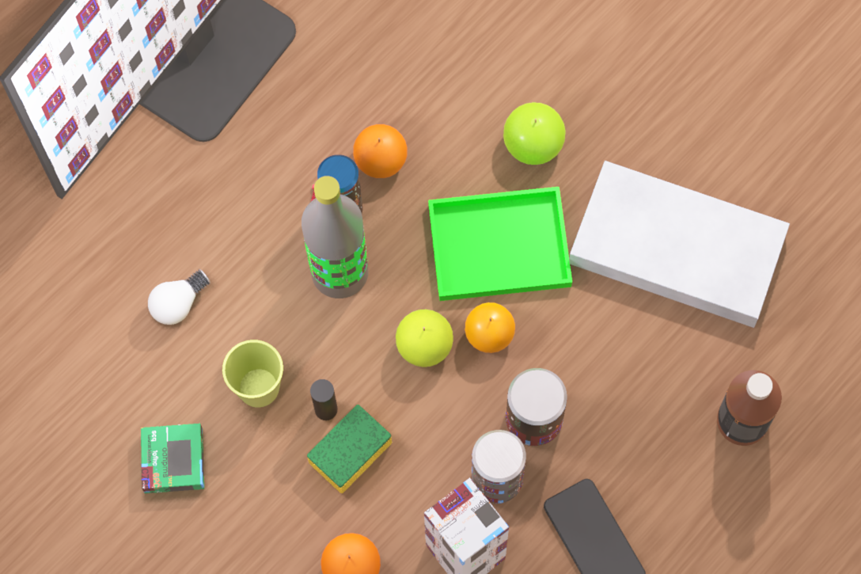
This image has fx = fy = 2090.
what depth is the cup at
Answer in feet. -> Around 8.9 feet
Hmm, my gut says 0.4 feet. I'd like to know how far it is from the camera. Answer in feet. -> Around 8.9 feet
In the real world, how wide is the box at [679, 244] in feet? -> Around 0.5 feet
